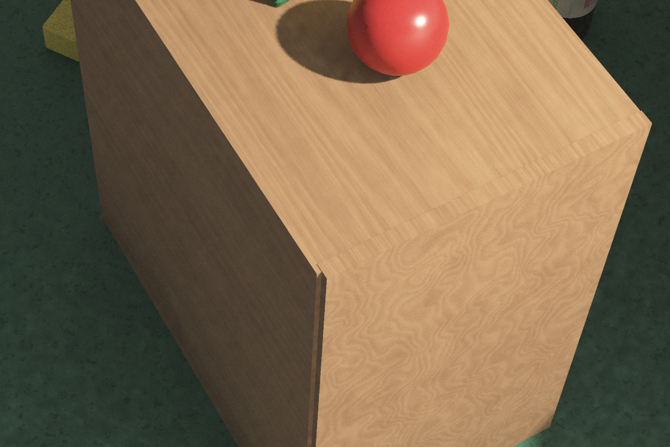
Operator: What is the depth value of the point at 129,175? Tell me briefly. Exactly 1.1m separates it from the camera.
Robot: Depth: 1.1m.
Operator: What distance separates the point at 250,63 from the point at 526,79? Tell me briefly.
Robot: It comes to 0.15m.
